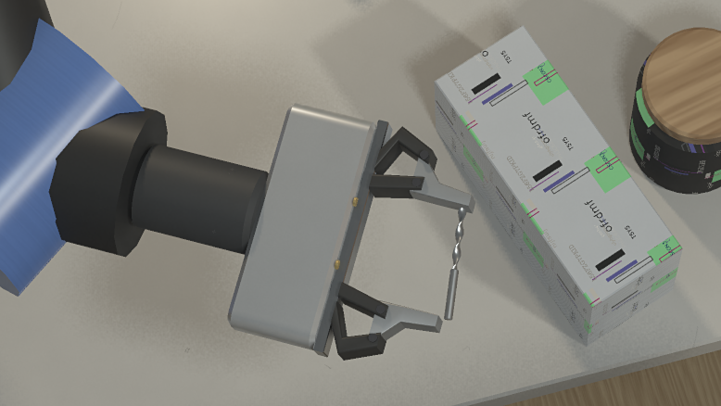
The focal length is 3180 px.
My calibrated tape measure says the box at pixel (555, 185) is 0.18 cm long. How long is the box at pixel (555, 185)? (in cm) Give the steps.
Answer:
0.18 cm can't be right, so I'll go by the picture.
Distance ~ 187.5 cm
Endpoints: (469, 59), (642, 309)
Span in the image = sqrt((642 - 469)**2 + (309 - 59)**2) = 304 px
Physical span = distance * span in the image / focal length = 187.5 * 304 / 3180 = 17.9 cm
